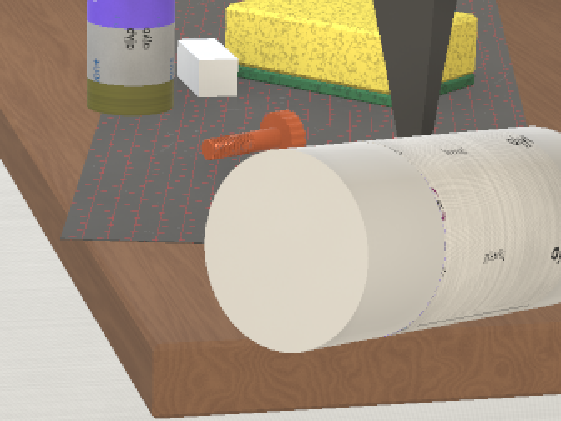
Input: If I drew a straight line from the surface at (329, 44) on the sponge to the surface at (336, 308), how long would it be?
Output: 25 in
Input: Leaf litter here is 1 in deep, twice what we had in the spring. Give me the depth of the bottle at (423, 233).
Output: 34 in
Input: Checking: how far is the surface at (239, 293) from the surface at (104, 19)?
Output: 22 in
